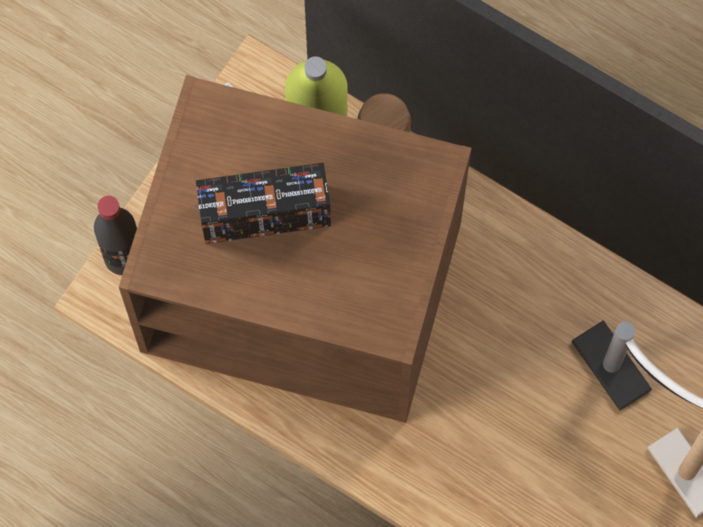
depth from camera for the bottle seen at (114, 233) 3.31 m
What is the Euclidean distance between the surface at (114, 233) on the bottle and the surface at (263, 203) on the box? 0.34 m
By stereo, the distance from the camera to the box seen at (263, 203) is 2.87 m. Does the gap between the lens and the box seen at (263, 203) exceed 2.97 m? no
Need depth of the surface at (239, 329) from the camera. 3.06 m
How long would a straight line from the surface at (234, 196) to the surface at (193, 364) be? 0.4 m
